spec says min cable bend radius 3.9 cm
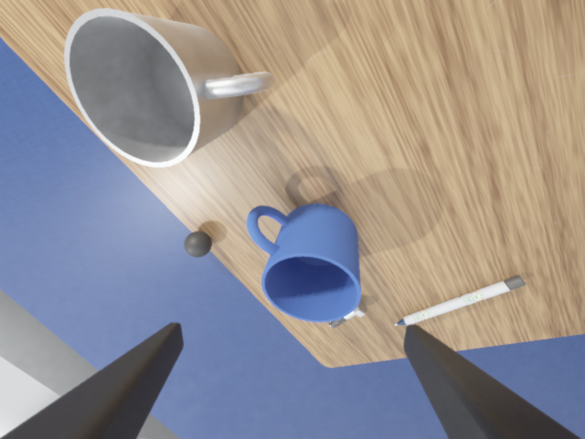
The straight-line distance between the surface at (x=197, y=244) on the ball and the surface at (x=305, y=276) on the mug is 12.7 cm.
